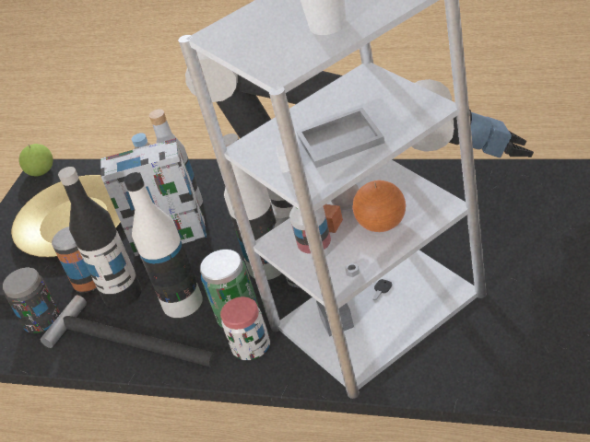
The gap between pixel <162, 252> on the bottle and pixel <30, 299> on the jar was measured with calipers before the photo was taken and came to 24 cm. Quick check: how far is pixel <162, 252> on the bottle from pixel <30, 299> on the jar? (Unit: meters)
0.24 meters.

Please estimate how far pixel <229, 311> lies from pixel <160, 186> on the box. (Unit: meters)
Approx. 0.28 meters.

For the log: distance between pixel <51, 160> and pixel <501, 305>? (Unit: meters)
Approx. 0.93 meters.

